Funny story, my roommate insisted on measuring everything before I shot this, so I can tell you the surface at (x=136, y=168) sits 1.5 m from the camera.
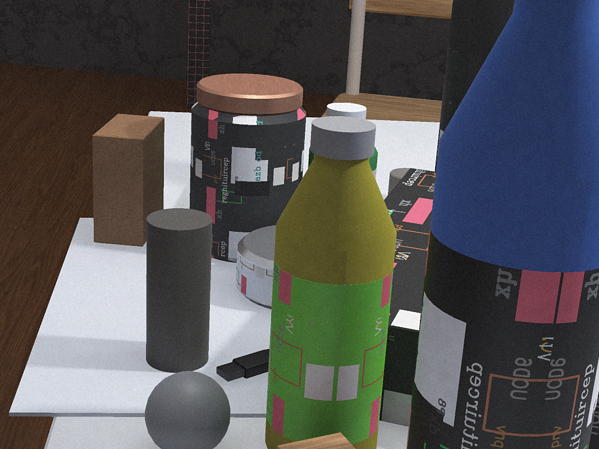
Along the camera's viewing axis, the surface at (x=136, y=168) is 1.5 m out.
